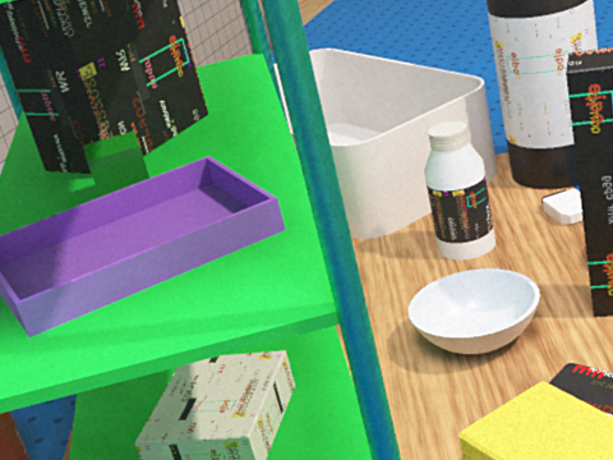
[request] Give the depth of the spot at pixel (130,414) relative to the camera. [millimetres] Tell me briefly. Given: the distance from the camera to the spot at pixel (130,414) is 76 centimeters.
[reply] You said it's 760 millimeters.
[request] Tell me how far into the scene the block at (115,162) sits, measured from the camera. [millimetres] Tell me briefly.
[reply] That's 644 millimeters.
